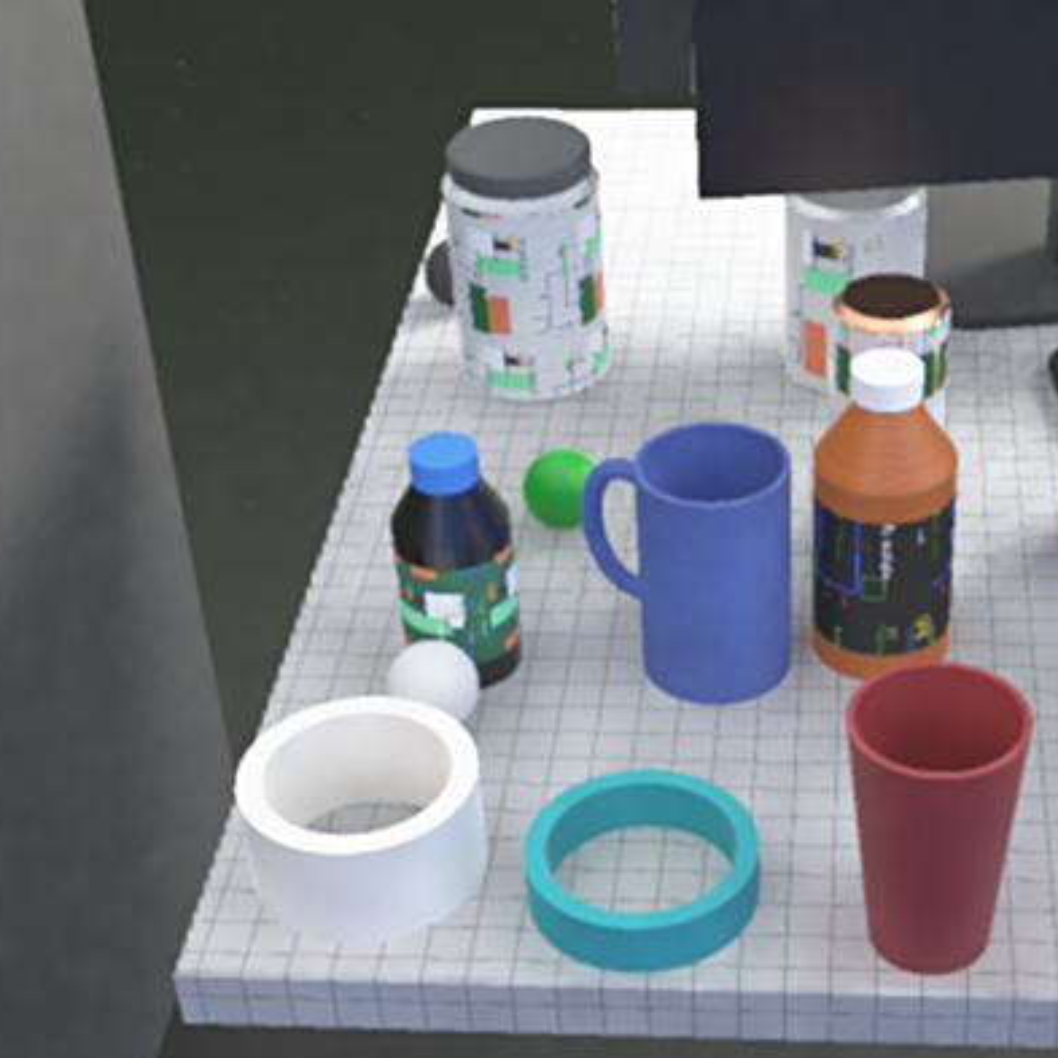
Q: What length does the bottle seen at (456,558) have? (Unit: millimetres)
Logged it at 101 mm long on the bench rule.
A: 101 mm, going by the figure you gave.
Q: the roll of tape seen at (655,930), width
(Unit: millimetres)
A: 92 mm
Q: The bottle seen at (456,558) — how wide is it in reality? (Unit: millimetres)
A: 51 mm wide.
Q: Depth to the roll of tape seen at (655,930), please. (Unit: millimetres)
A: The camera is 879 mm from the roll of tape seen at (655,930).
